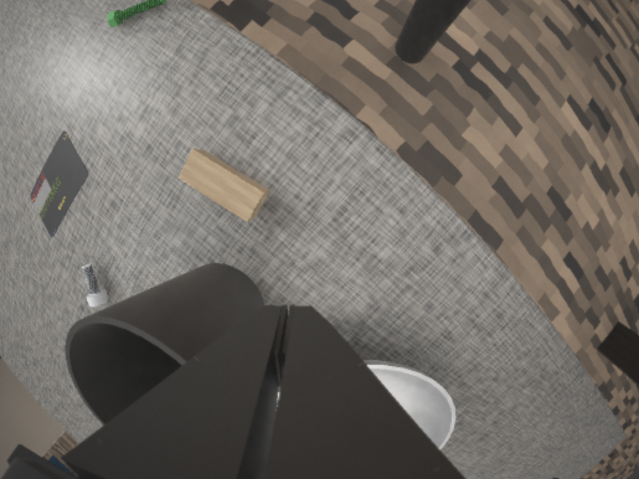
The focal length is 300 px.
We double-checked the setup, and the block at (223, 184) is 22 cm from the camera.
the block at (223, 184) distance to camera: 22 cm
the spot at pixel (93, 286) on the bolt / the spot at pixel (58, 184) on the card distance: 12.5 cm
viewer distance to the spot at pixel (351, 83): 96.6 cm
